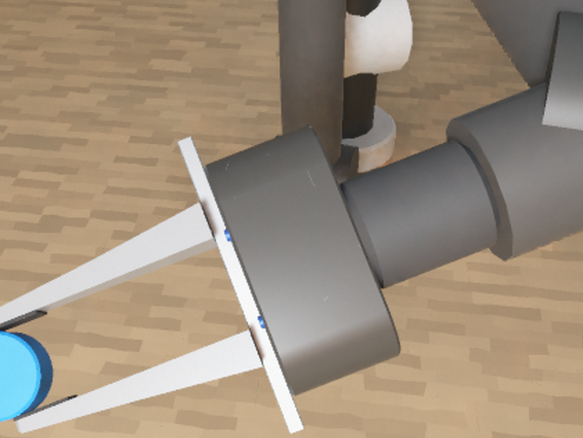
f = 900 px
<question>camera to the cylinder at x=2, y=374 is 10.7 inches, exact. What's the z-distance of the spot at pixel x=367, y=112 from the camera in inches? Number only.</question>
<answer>35.8</answer>
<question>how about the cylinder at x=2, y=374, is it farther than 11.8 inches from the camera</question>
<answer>no</answer>
